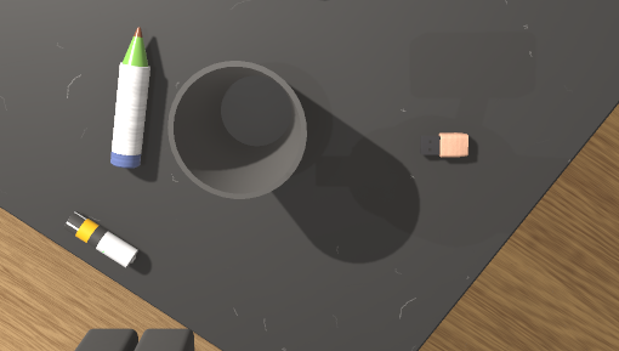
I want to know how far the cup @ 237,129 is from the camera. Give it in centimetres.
~40.3 cm
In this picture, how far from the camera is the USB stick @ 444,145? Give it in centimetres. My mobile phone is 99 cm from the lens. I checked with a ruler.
~39.4 cm
